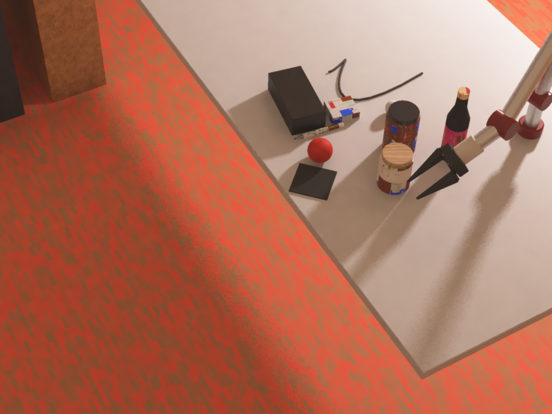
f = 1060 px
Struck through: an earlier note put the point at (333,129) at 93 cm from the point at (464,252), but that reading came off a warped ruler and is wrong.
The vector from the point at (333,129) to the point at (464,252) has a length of 52 cm.
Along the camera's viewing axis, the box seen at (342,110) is 287 cm out.
